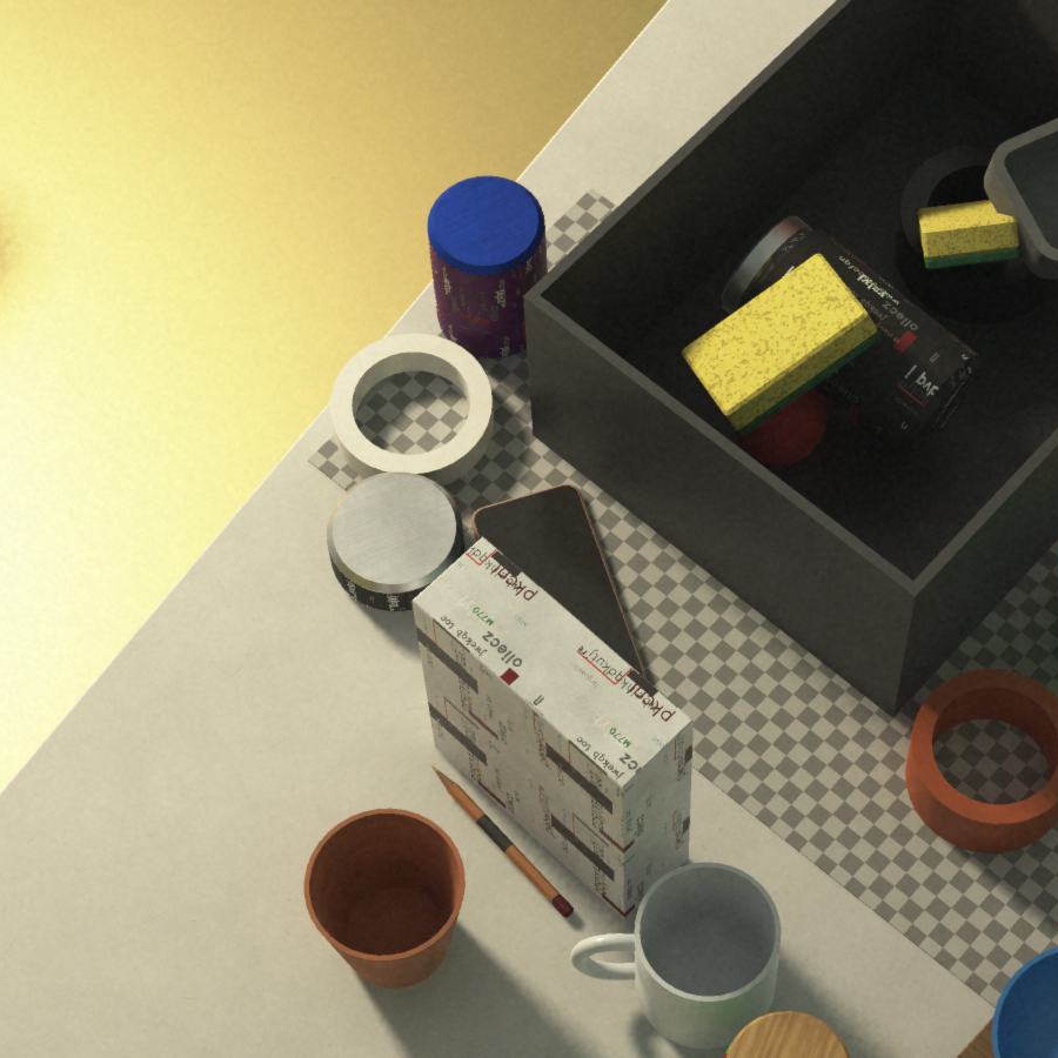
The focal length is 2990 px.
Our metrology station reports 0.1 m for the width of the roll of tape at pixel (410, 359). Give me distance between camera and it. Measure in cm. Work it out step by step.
True size = 10.0 cm (your figure)
Edge pixels: (330, 399), (493, 416)
Apparent size = √((493 - 330)² + (416 - 399)²) = 164 px
Distance = focal length × true size / apparent size = 2990 × 10.0 / 164 = 182.3 cm
